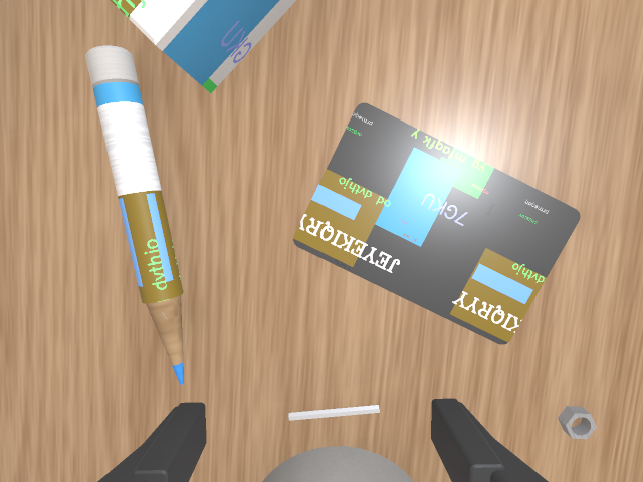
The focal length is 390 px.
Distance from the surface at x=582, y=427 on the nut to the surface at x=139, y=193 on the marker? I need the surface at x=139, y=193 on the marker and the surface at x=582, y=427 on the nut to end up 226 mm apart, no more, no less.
~174 mm
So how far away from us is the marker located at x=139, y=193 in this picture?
~124 mm
